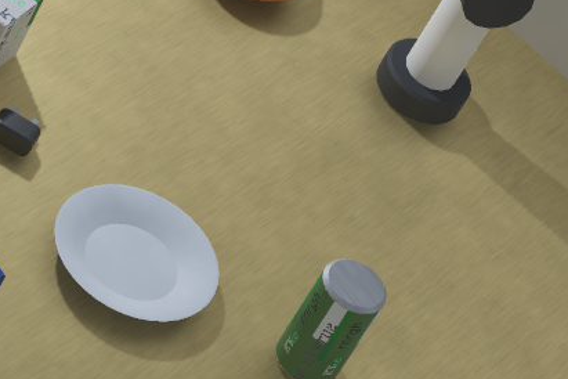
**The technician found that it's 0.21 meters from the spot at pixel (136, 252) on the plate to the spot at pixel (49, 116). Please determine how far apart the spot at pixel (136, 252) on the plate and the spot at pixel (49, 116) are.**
According to the information above, 0.21 meters.

